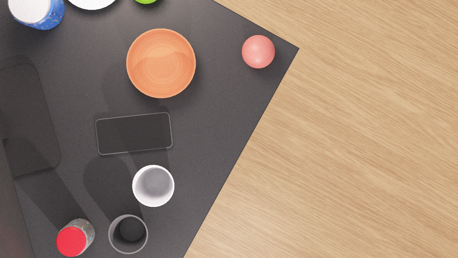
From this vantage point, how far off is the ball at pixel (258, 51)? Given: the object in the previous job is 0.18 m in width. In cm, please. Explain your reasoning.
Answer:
Physical span ≈ 6.5 cm
Edges: (241, 51), (274, 51)
Span in the image = 274 - 241 = 33 px
Focal length ≈ 930 px
Distance from the camera = focal length · physical span / span in the image = 930 · 6.5 / 33 = 183.2 cm
